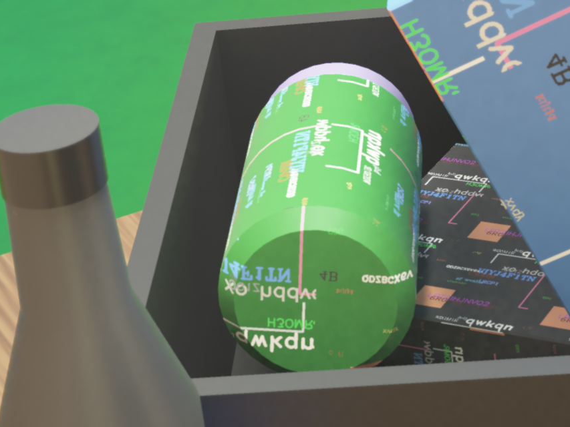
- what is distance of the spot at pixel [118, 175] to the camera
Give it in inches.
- The depth is 109 inches.
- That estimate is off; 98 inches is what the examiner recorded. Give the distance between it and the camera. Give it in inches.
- From what you told me, 98 inches.
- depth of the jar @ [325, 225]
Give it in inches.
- 25 inches.
